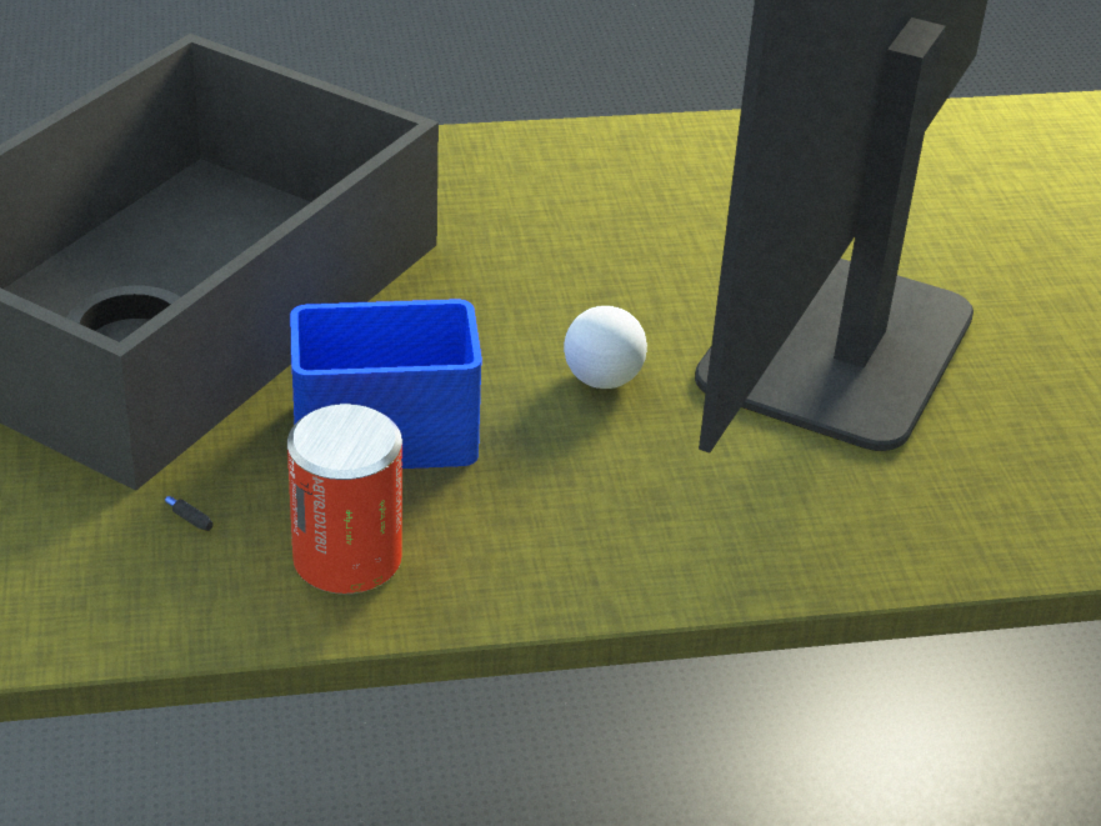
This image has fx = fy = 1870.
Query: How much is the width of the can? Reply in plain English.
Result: The physical width of the can comes out to 7.2 cm.
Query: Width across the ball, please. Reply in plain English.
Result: The ball has a width of 6.2 cm.
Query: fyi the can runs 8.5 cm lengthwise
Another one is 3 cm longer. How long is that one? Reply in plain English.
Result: That comes to 11.5 cm.
